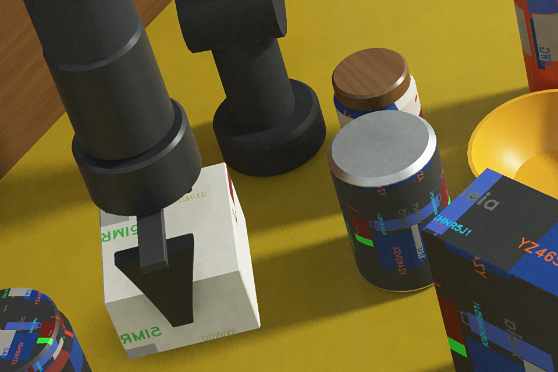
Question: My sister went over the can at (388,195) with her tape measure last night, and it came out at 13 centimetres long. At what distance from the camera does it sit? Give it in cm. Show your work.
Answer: Real span ≈ 13.0 cm (as stated)
Edge pixels: (372, 112), (416, 289)
Apparent span = √((416 - 372)² + (289 - 112)²) = 182 px
Focal length ≈ 1700 px
Distance from the camera = focal length · real span / apparent span = 1700 · 13.0 / 182 = 121.4 cm
